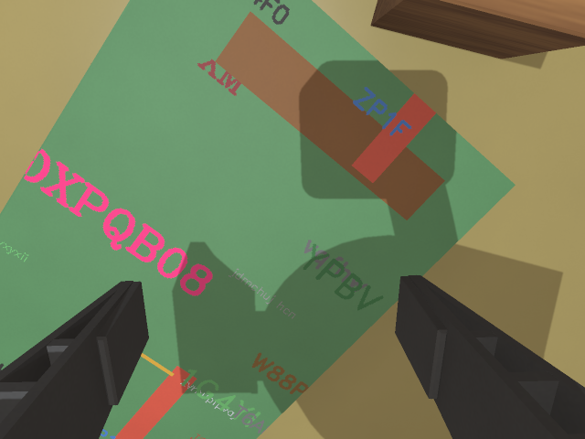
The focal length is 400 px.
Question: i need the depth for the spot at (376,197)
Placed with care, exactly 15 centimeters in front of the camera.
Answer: From what you told me, 15 centimeters.

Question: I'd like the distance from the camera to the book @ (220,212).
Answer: That's 15 centimeters.

